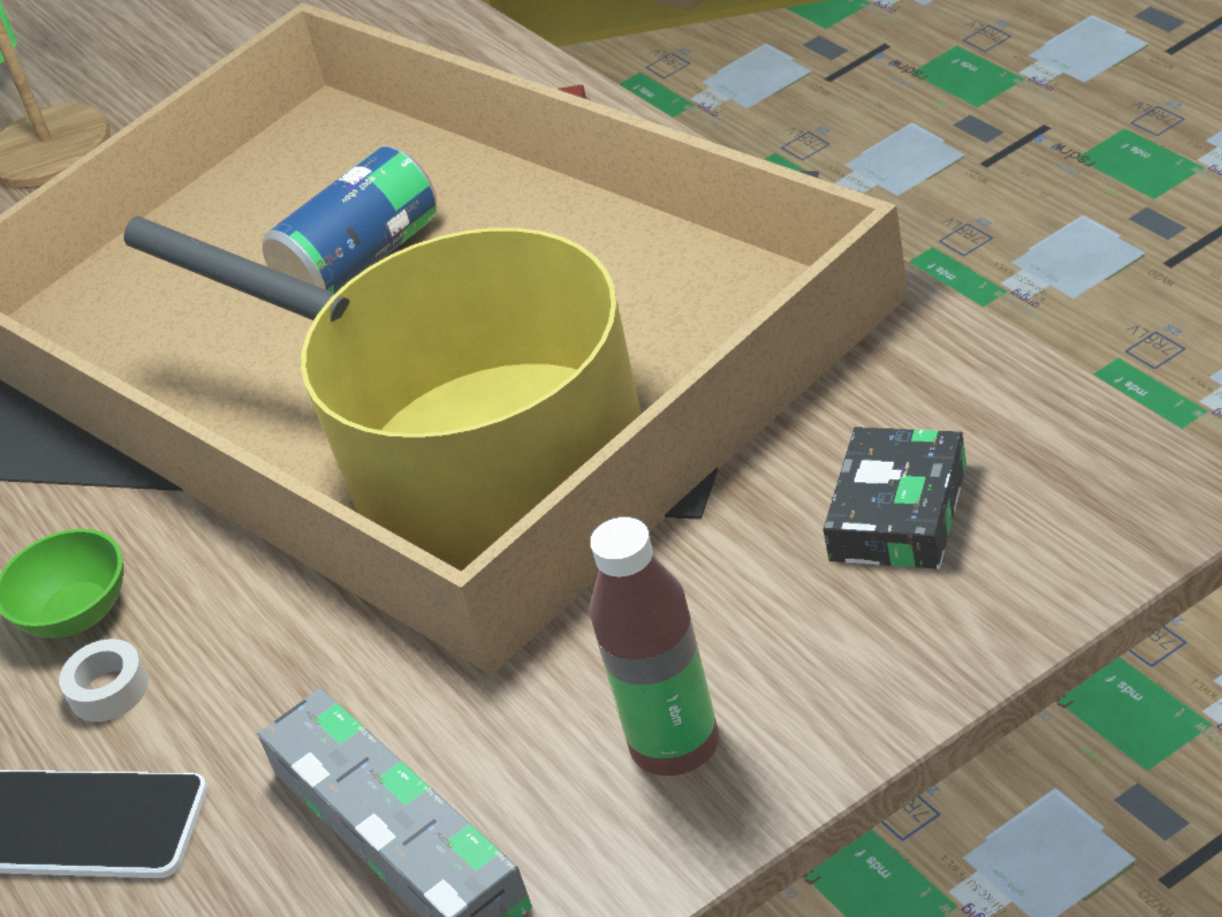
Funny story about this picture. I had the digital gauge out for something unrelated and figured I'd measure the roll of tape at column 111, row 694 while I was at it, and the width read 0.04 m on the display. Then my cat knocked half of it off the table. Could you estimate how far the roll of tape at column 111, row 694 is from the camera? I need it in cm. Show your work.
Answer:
Real size ≈ 4.0 cm (your figure)
Opposite edges: (66, 699), (141, 661)
Size in pixels = sqrt((141 - 66)^2 + (699 - 661)^2) = 84 px
Focal length ≈ 2250 px
Distance from the camera = focal length * real size / size in pixels = 2250 * 4.0 / 84 = 107.1 cm
